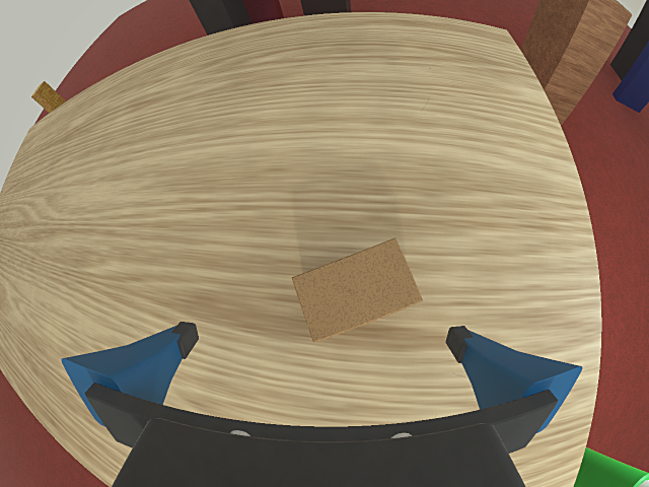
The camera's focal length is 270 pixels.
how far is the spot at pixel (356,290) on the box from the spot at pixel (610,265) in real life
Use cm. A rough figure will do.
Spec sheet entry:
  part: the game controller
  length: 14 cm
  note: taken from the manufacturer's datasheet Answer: 124
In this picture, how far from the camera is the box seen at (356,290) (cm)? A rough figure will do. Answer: 16
